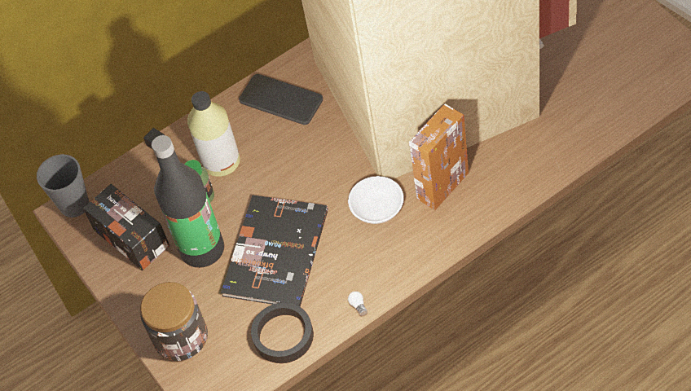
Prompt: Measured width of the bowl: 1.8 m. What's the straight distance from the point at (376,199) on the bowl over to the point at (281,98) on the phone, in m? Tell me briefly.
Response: Estimated: 0.3 m.

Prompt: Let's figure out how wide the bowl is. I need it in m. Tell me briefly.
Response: Roughly 0.1 m. The 1.8 m figure must have the wrong number or unit.

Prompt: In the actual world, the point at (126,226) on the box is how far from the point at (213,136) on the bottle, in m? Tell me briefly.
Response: 0.2 m or so.

